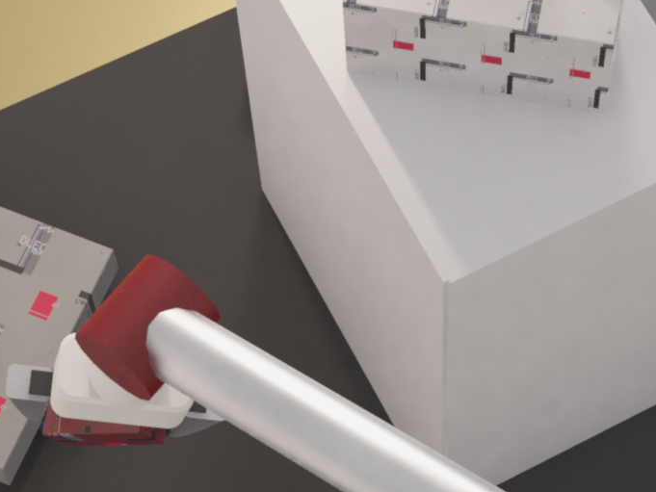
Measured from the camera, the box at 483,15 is 1.58 m away.
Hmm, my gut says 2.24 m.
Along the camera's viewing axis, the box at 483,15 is 1.58 m out.
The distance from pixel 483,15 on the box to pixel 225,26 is 0.66 m.
